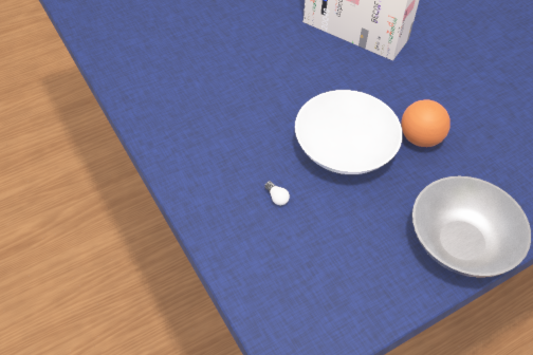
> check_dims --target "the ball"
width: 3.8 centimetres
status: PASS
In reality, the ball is 3.8 centimetres wide.
